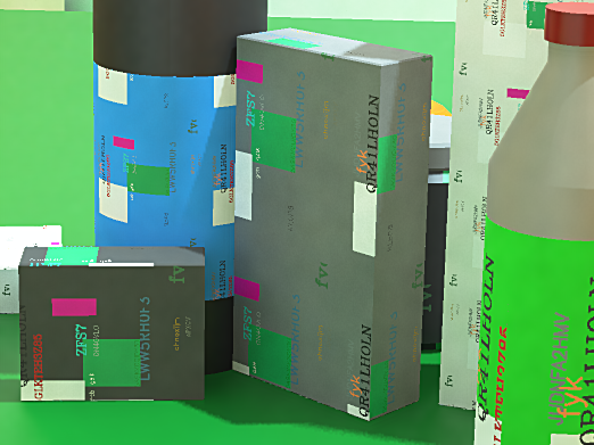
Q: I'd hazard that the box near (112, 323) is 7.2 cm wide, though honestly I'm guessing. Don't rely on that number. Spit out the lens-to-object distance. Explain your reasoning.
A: Physical size ≈ 8.8 cm
Opposite edges: (19, 324), (204, 324)
Size in pixels = 204 - 19 = 185 px
Focal length ≈ 1710 px
Distance = focal length · physical size / size in pixels = 1710 · 8.8 / 185 = 81.3 cm
